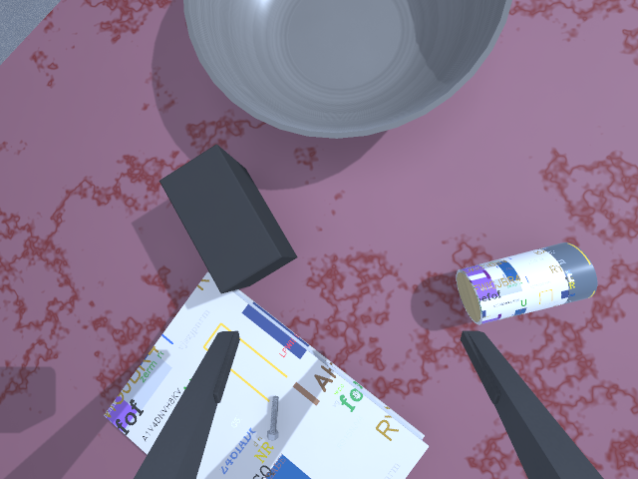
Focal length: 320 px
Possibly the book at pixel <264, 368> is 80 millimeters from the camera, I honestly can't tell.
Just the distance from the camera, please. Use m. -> 0.203
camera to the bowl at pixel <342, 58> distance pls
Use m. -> 0.218
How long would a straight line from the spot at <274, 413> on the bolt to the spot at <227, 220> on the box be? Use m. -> 0.121
